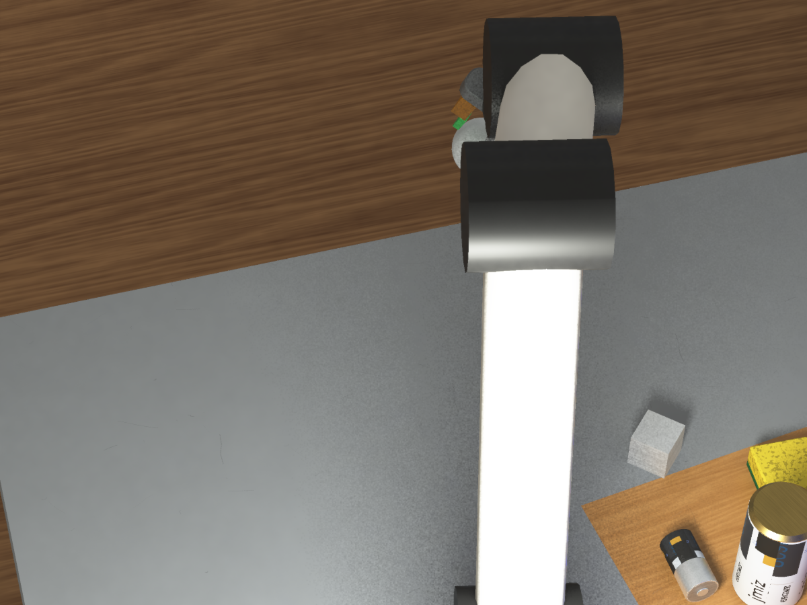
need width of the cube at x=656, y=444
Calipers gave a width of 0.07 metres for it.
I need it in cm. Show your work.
Physical size ≈ 7.0 cm (your figure)
There's nothing to calculate: the width is 7.0 cm.
